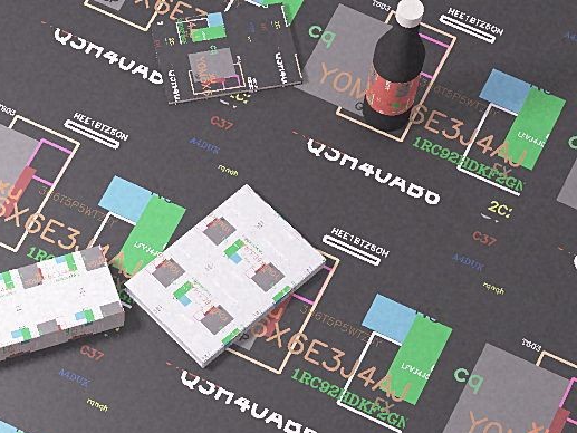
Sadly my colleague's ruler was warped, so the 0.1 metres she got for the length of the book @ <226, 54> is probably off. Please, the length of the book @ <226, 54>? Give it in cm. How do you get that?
Distance ≈ 284.4 cm
Edges: (158, 64), (292, 43)
Size in pixels = sqrt((292 - 158)^2 + (64 - 43)^2) = 136 px
Focal length ≈ 2260 px
Actual size = distance * size in pixels / focal length = 284.4 * 136 / 2260 = 17.1 cm
